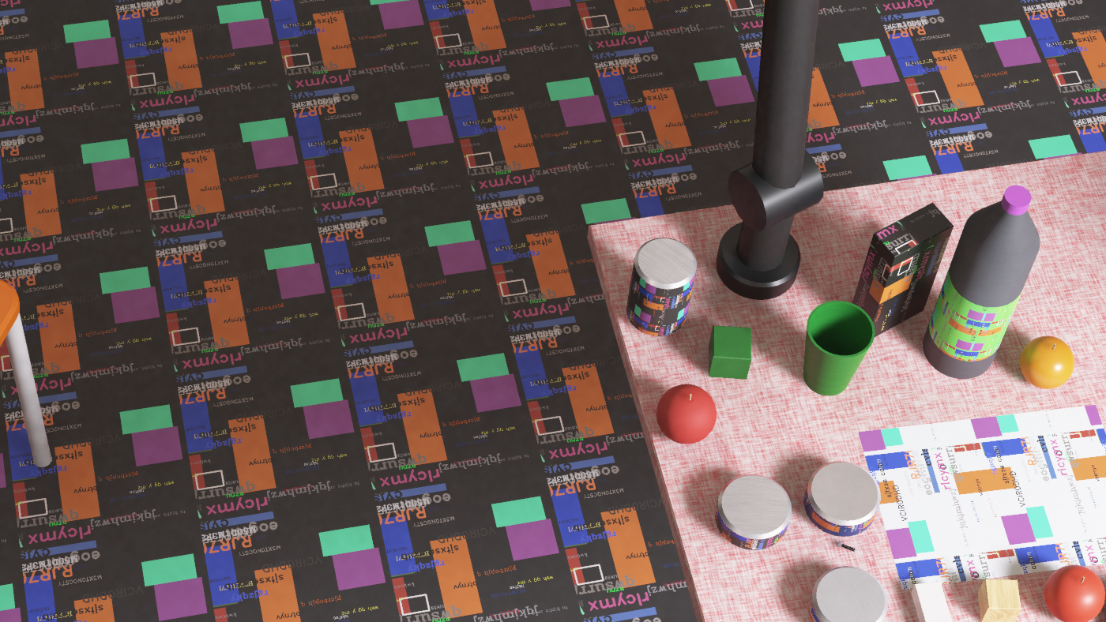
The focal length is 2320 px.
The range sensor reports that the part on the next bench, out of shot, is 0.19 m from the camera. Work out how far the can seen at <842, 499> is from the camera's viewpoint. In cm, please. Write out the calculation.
Actual span ≈ 8.3 cm
Edges: (807, 485), (876, 512)
Span in the image = √((876 − 807)² + (512 − 485)²) = 74 px
Depth = focal length × actual span ÷ span in the image = 2320 × 8.3 ÷ 74 = 260.2 cm
